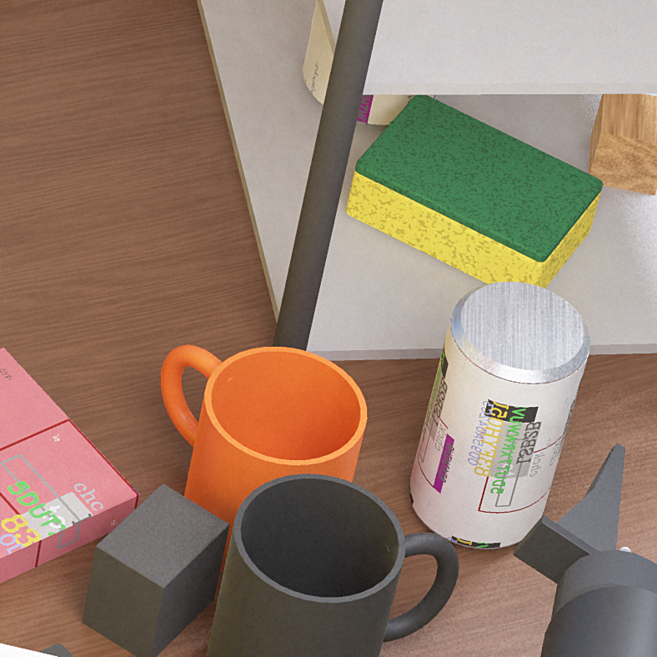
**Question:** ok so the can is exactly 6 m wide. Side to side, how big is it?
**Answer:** It looks closer to 6cm, so I'd double-check that 6 m.

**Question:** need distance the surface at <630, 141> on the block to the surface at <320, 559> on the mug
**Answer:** approximately 36cm

